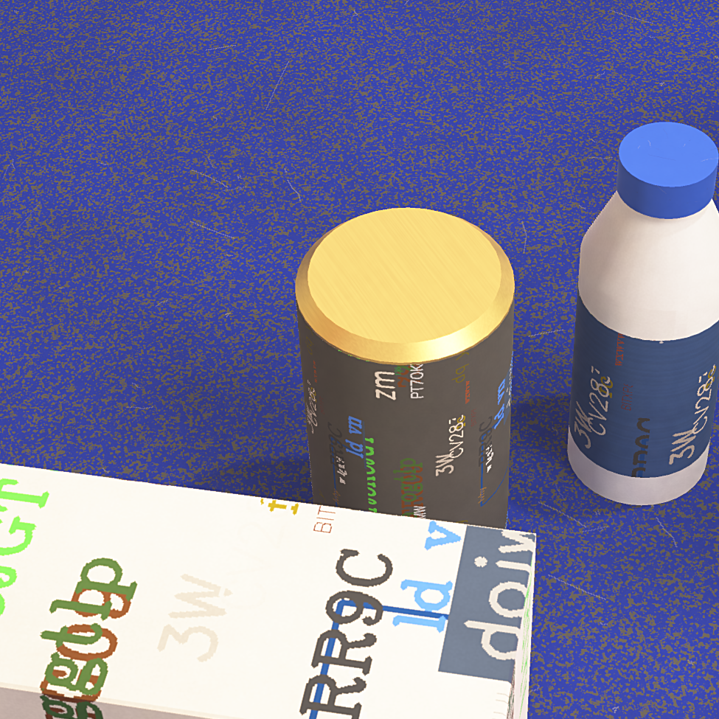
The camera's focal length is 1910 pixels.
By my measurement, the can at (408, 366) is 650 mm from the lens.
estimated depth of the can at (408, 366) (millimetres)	650
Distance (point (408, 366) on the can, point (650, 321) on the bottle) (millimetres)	105
